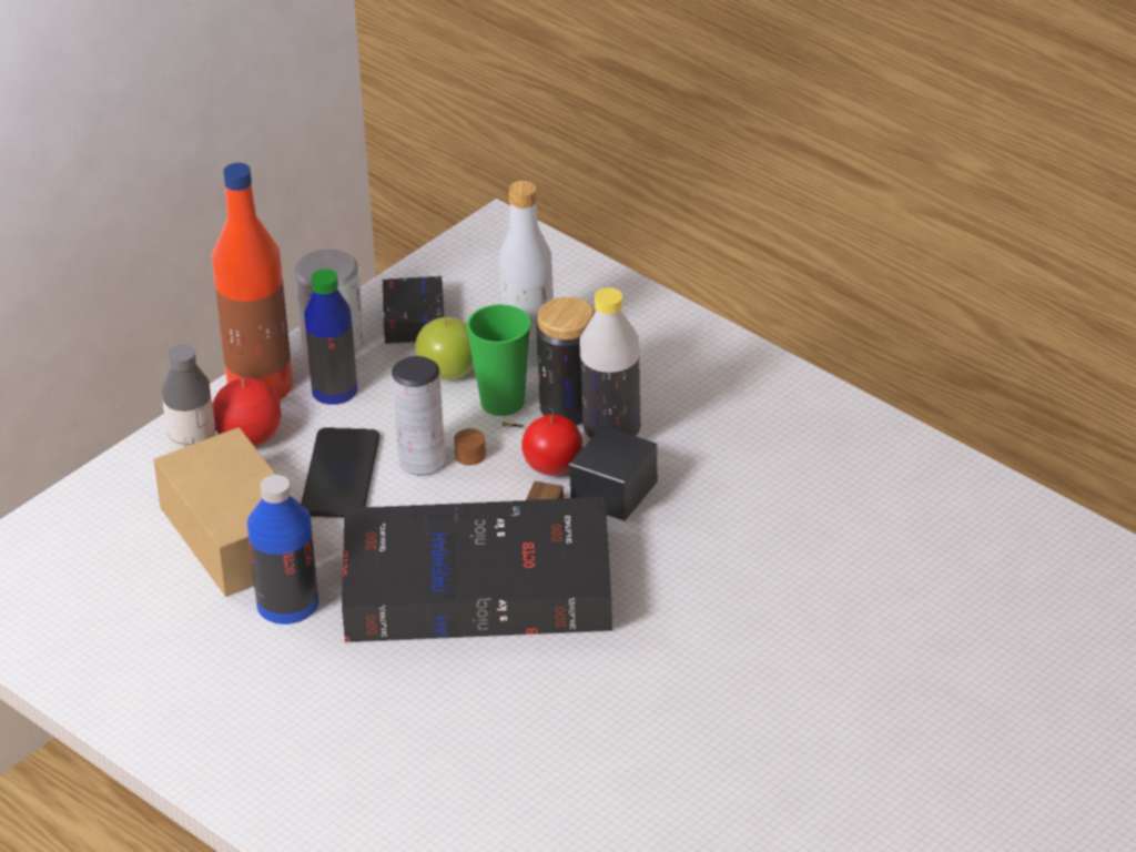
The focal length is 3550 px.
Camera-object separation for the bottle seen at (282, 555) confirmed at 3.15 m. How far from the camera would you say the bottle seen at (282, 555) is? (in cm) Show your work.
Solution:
Depth = 315.0 cm (from the question)
So the depth is 315.0 cm.
